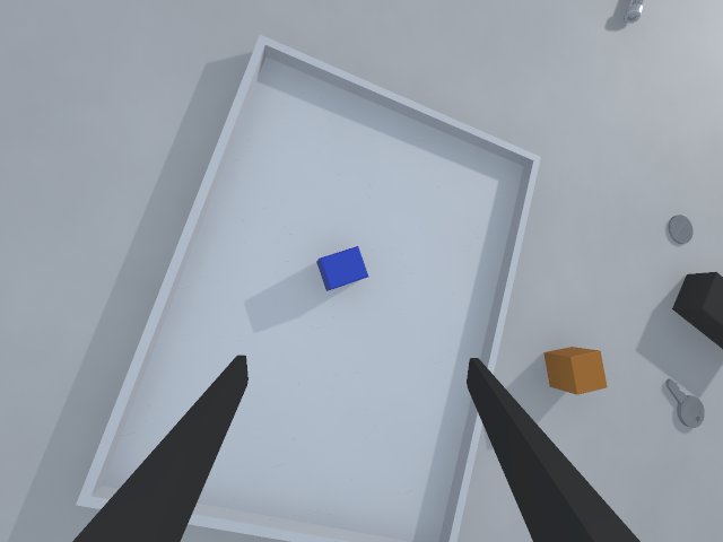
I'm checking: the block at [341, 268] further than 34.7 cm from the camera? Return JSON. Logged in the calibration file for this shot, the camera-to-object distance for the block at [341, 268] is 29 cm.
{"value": false}

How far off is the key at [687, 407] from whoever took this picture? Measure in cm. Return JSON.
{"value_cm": 38.7}

